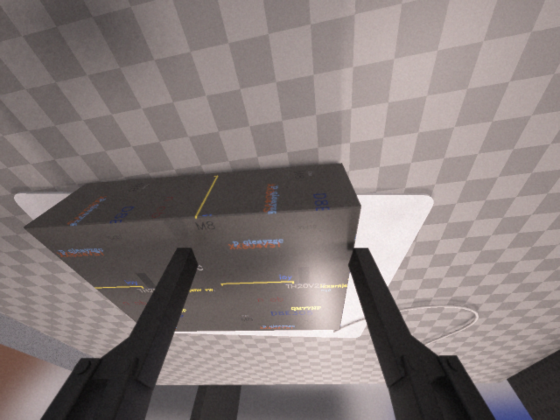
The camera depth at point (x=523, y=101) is 12.8 cm.
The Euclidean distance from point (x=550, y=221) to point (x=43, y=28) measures 39.4 cm.
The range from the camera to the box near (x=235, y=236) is 12.9 cm.
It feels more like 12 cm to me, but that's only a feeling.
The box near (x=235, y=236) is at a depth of 12.9 cm.
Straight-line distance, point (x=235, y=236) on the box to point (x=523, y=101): 19.6 cm.
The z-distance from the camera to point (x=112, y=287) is 17.1 cm.
